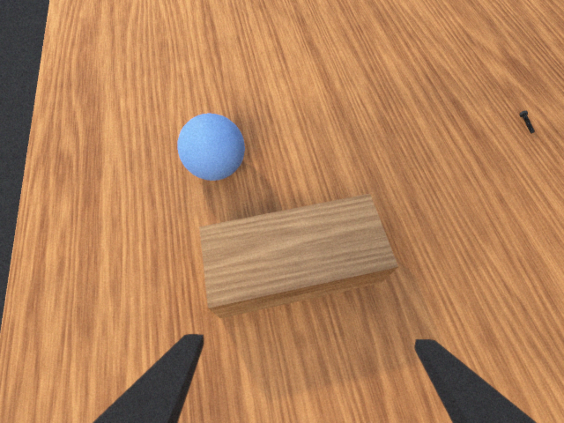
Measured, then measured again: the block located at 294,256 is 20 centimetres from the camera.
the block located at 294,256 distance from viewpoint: 20 centimetres.
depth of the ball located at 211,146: 22.9 centimetres.
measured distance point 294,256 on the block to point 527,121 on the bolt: 25.3 centimetres.
